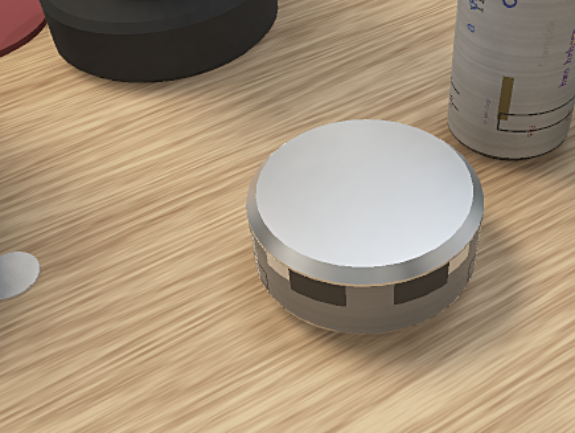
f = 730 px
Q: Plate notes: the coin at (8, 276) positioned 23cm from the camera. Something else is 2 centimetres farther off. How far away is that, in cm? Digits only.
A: 25
